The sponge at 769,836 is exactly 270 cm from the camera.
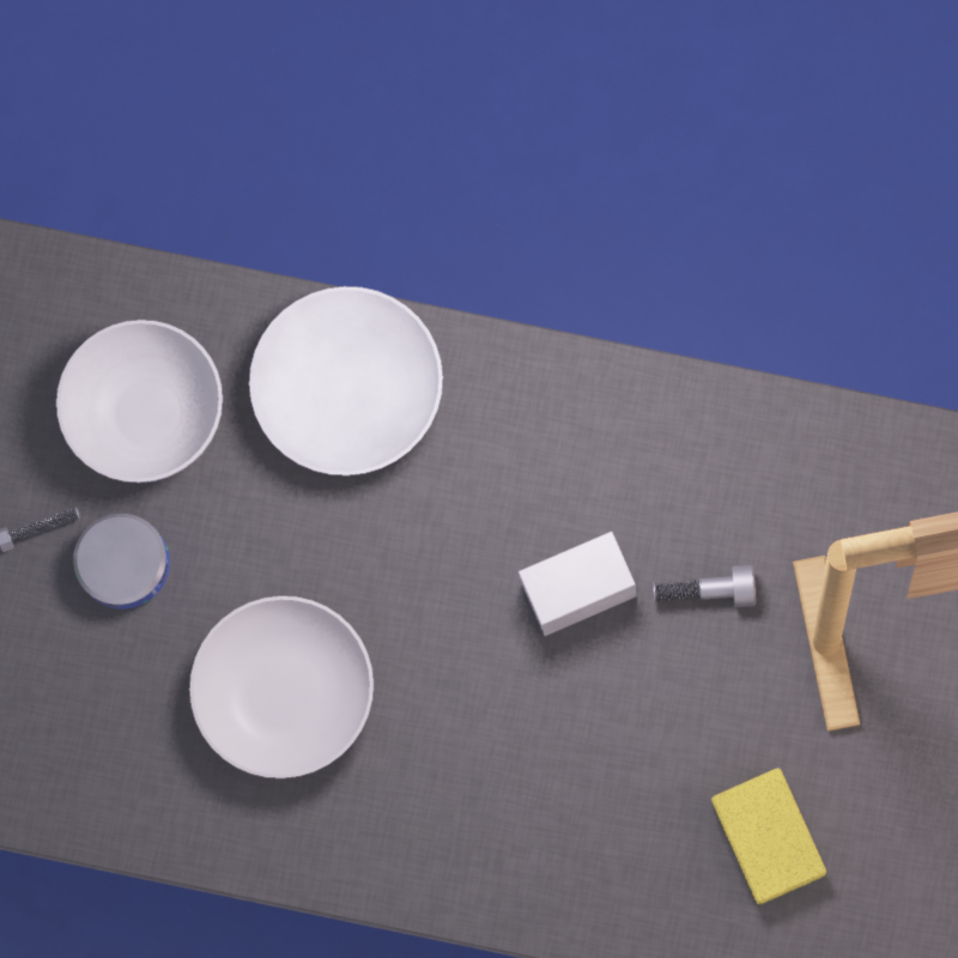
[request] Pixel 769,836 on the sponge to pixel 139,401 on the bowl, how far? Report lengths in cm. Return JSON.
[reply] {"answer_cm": 56}
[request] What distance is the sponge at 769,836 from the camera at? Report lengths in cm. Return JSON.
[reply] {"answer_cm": 270}
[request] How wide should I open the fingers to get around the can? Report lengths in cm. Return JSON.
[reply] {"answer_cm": 7}
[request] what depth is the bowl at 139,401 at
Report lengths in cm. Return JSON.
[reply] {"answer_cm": 278}
